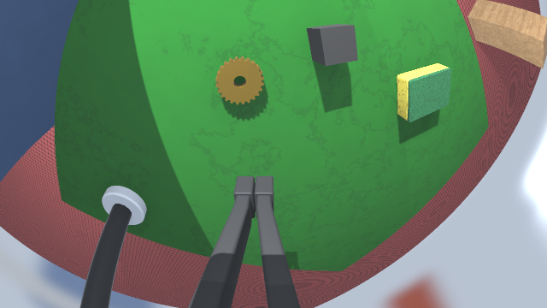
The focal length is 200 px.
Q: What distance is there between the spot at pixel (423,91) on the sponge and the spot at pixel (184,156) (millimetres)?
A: 375 millimeters.
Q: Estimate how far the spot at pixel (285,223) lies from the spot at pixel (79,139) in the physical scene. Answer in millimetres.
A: 418 millimeters.
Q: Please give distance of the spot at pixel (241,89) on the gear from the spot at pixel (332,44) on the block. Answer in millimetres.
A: 112 millimeters.
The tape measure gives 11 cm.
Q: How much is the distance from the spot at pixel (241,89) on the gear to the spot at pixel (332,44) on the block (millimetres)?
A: 110 millimeters.
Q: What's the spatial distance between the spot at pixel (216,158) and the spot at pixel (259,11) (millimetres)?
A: 200 millimeters.
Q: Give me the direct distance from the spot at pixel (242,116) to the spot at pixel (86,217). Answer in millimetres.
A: 1985 millimeters.
